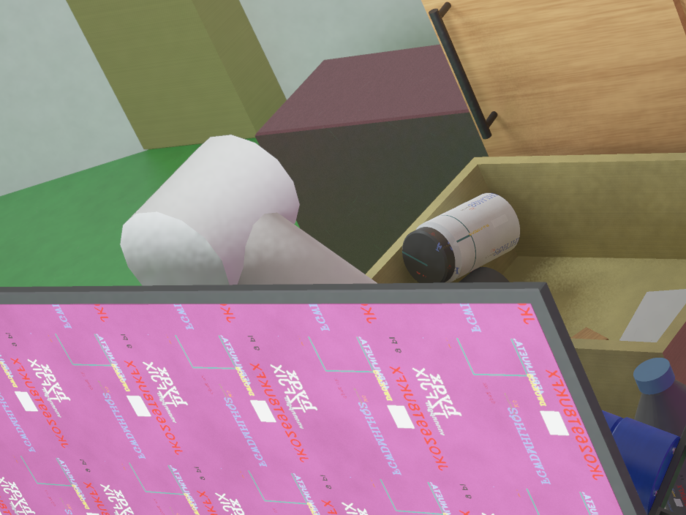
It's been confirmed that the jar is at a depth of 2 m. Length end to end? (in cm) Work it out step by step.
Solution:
Distance from the camera = 200.0 cm, as given
Endpoints: (407, 267), (515, 213)
Size in the image = √((515 − 407)² + (267 − 213)²) = 121 px
Focal length ≈ 2070 px
Real size = distance from the camera × size in the image / focal length = 200.0 × 121 / 2070 = 11.7 cm
